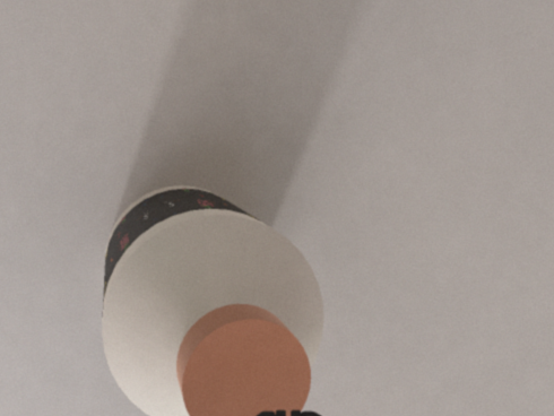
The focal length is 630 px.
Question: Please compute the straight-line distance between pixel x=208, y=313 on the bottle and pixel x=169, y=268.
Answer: 2.3 centimetres

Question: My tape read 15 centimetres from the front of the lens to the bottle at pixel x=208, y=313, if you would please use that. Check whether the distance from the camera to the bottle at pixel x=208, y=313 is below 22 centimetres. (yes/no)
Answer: Yes

